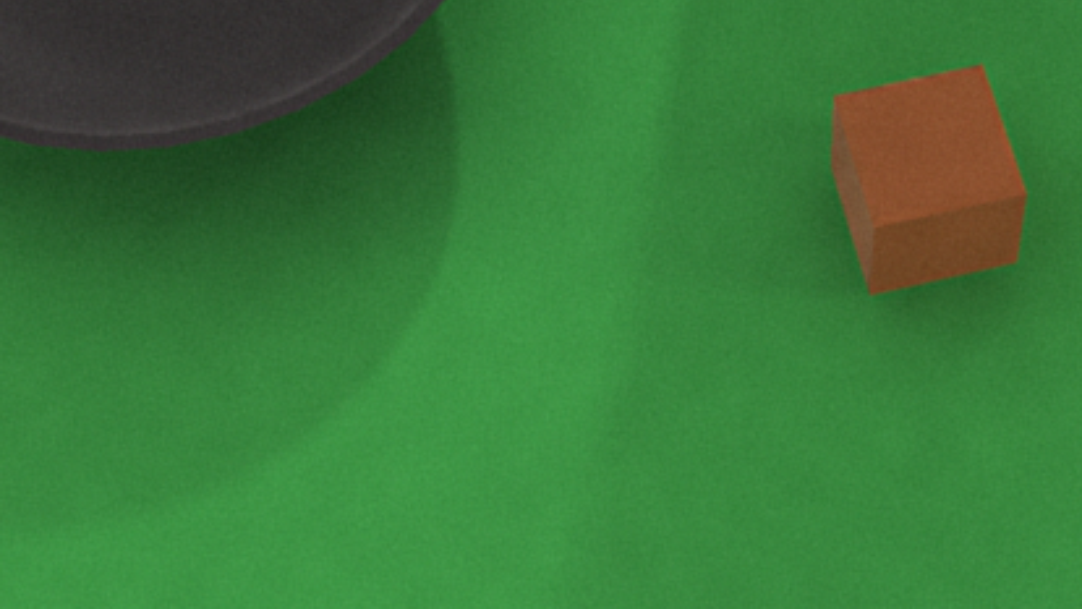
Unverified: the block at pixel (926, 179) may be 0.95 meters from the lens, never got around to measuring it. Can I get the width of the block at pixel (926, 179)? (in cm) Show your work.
Depth ≈ 50.1 cm
Edge pixels: (843, 197), (1011, 159)
Size in pixels = √((1011 − 843)² + (197 − 159)²) = 172 px
Focal length ≈ 3010 px
True size = depth × size in pixels / focal length = 50.1 × 172 / 3010 = 2.9 cm
